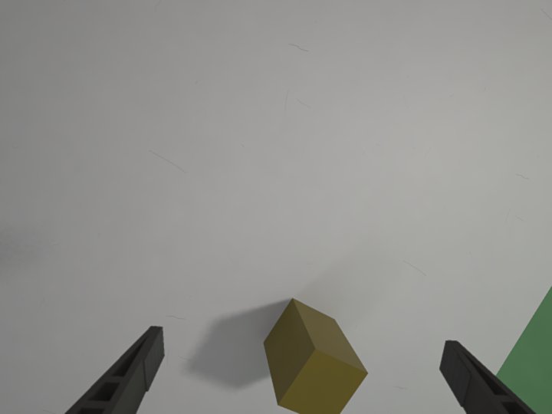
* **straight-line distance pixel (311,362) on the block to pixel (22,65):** 27.5 cm.
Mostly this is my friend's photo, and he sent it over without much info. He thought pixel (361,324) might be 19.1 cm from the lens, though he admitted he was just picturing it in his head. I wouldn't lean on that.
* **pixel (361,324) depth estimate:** 32 cm.
